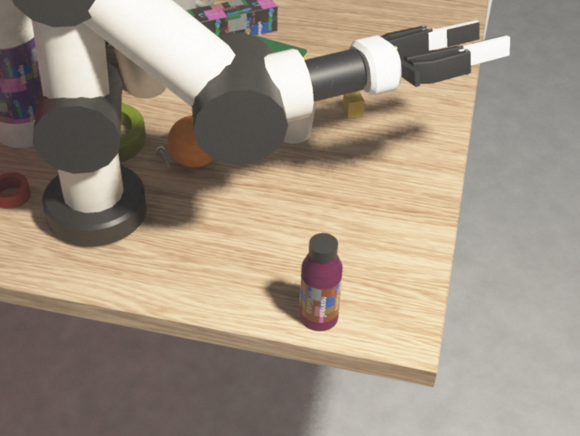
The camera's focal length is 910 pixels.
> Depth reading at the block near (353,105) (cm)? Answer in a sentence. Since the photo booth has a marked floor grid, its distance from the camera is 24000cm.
That 24000cm doesn't fit this picture. I'd estimate 125.1cm.
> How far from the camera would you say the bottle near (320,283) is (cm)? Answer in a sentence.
It's about 94.1cm away.
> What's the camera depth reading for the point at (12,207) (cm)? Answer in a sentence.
I'd say 112.3cm.
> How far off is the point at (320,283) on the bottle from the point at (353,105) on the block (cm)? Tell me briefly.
Straight line: 38.6cm.
